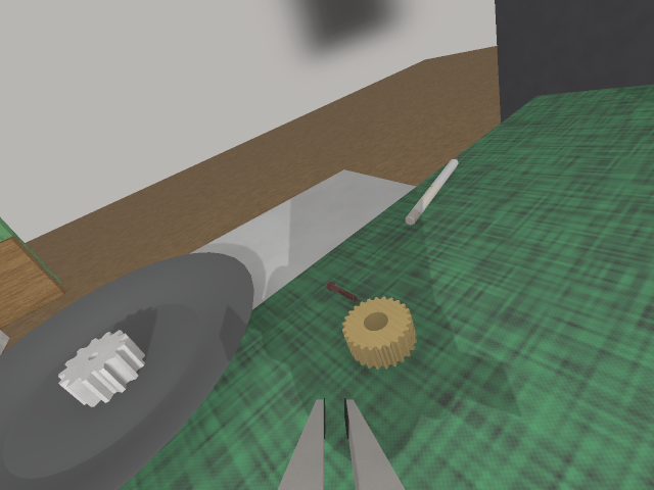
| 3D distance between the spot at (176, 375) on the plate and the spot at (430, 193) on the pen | 246 mm. |
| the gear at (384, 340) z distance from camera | 170 mm. |
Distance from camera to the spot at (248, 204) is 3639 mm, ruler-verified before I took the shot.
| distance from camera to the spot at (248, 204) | 3639 mm. |
